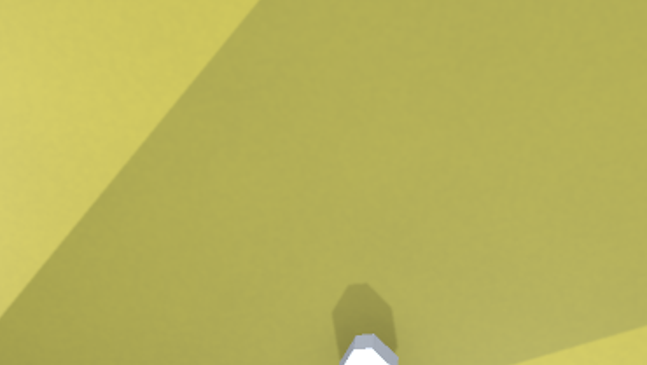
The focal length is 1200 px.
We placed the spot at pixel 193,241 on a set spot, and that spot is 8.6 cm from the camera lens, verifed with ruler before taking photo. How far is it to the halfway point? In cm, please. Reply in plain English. That would be 4.3 cm.
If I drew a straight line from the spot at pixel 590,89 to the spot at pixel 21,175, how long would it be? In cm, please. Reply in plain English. A string stretched from the spot at pixel 590,89 to the spot at pixel 21,175 would measure 3.9 cm.
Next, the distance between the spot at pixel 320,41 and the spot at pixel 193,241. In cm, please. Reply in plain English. Going straight from the spot at pixel 320,41 to the spot at pixel 193,241 covers 1.8 cm.
